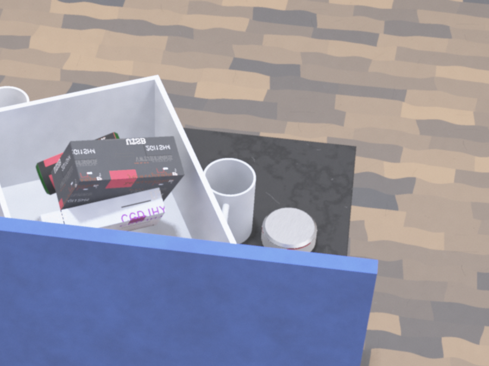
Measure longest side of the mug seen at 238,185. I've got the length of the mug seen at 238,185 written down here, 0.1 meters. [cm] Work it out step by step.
True size ≈ 10.0 cm (your figure)
No estimate is needed, so the answer is 10.0 cm.
